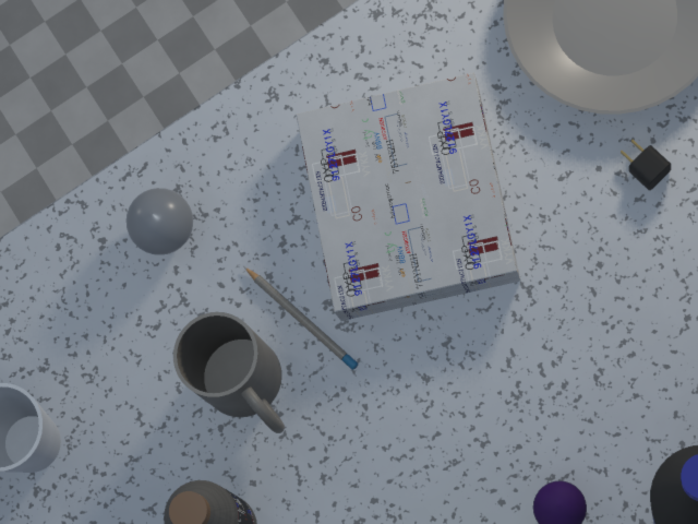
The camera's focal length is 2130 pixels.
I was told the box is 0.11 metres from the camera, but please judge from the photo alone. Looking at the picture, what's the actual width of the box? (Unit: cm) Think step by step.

Distance ≈ 175.9 cm
Endpoints: (315, 216), (498, 177)
Span in pixels = √((498 − 315)² + (216 − 177)²) = 187 px
True span = distance × span in pixels / focal length = 175.9 × 187 / 2130 = 15.4 cm
